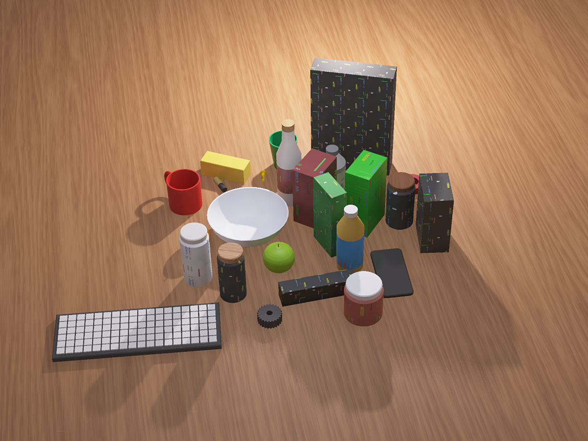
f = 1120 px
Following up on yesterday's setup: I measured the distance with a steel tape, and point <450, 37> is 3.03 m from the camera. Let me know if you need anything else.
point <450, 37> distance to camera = 3.03 m
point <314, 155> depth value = 2.42 m
